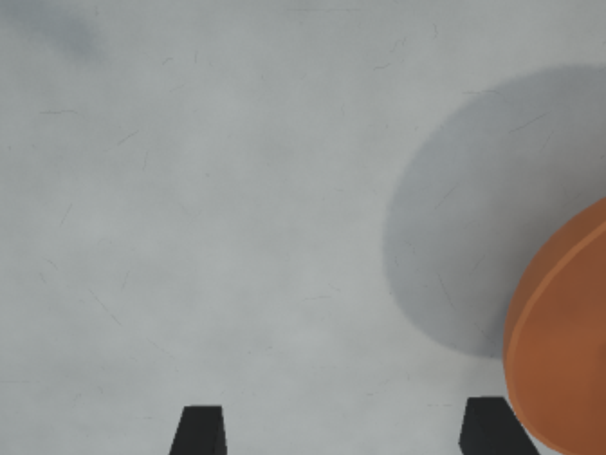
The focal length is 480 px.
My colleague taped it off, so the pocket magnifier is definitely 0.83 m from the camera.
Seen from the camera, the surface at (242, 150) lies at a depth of 0.21 m.
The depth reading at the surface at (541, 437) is 0.21 m.
